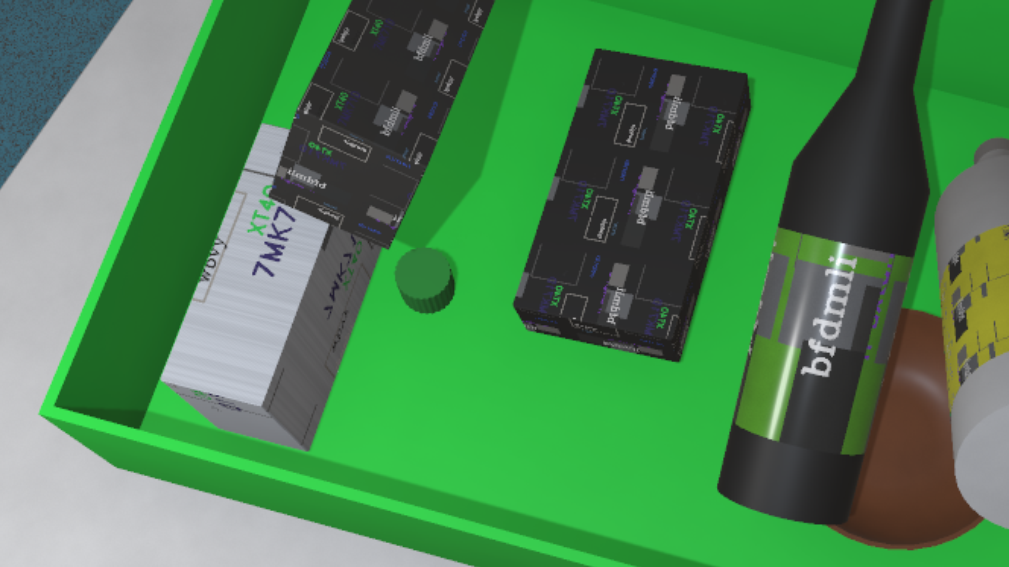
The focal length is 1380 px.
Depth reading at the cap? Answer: 855mm
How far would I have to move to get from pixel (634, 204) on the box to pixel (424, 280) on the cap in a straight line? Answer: 138mm
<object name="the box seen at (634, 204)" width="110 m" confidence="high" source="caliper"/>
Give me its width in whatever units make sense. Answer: That 110 m doesn't fit this picture. I'd estimate 107mm.
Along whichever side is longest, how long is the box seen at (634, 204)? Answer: 190mm
